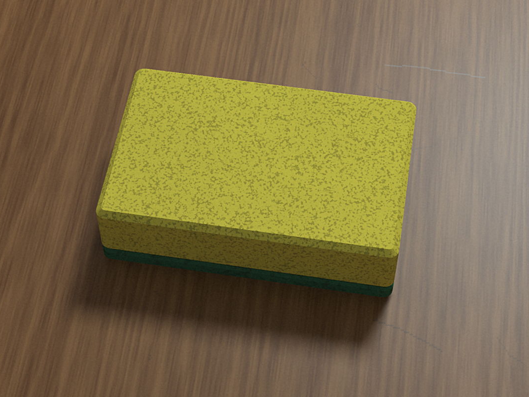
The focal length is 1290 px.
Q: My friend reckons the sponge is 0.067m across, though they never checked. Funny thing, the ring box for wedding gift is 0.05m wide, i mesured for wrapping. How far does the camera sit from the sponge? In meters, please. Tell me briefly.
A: Estimated at 0.438m.
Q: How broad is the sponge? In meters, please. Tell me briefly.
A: Probably around 0.07m.
